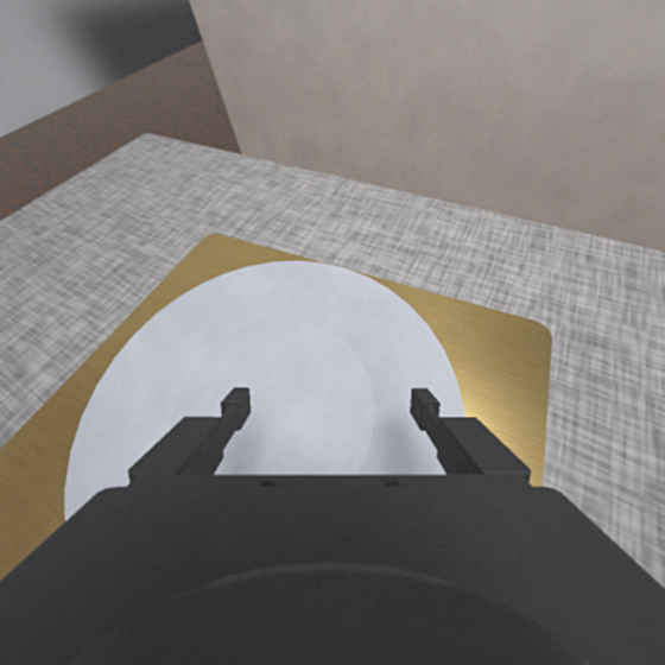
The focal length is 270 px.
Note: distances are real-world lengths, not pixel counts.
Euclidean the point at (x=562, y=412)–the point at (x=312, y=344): 18.9 cm.
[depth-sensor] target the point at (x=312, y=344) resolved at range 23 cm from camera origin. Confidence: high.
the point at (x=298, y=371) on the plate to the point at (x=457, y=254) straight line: 20.2 cm.
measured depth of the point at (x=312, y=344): 23 cm.
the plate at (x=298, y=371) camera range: 21.9 cm.
